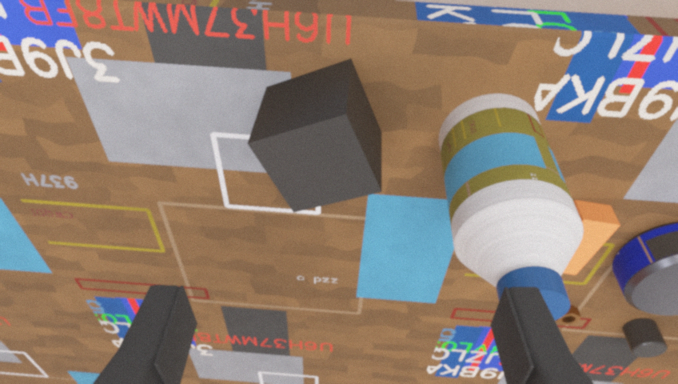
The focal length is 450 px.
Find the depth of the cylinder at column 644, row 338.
about 426 millimeters
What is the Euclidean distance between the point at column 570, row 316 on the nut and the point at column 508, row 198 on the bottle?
about 288 millimeters
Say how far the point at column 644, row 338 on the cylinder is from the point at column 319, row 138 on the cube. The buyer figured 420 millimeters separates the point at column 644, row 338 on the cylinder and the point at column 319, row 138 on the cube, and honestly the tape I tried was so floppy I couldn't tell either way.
about 388 millimeters
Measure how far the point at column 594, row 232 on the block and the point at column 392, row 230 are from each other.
about 148 millimeters
